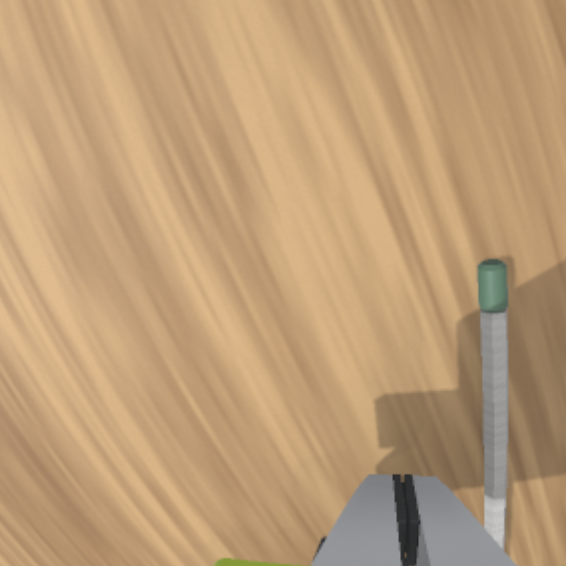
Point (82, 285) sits 121 millimetres from the camera.
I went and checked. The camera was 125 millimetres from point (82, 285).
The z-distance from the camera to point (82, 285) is 125 millimetres.
